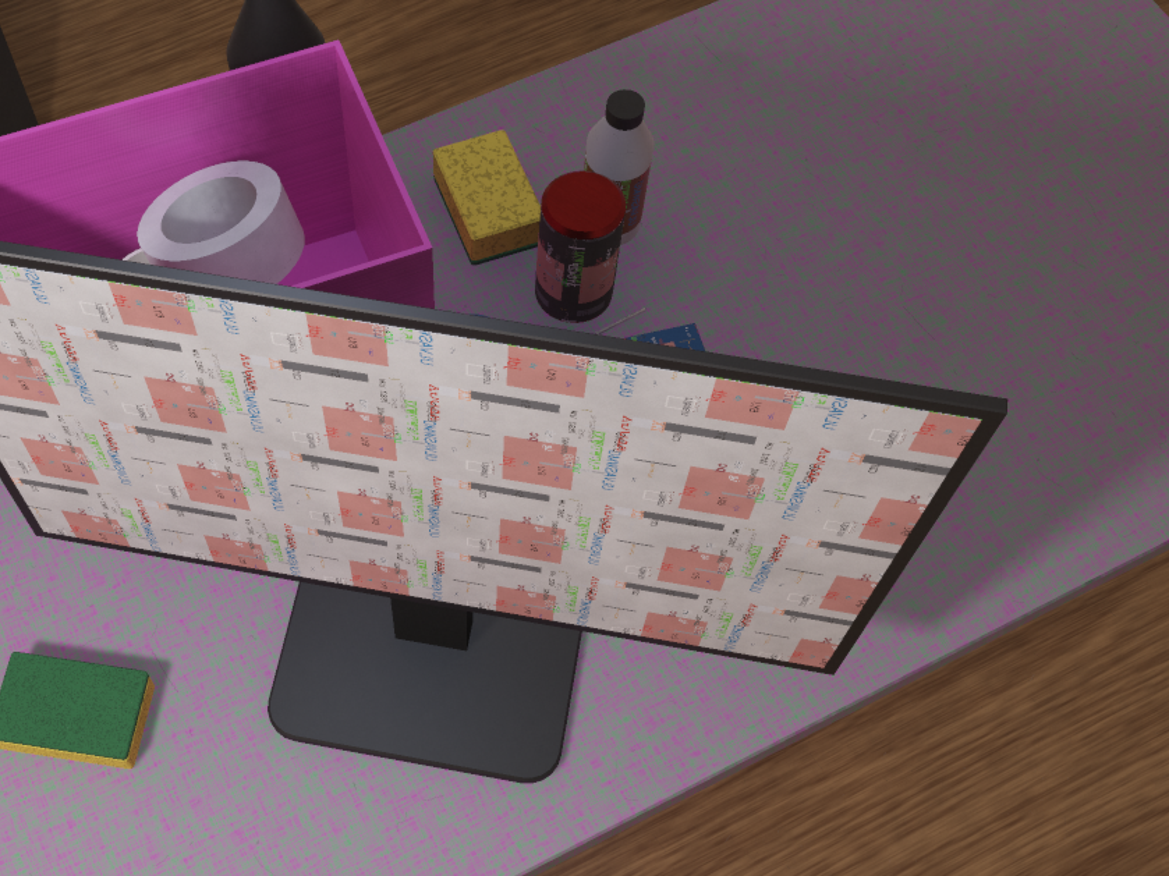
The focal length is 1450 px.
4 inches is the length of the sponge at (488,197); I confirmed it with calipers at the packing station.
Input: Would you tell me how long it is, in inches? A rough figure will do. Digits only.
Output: 4
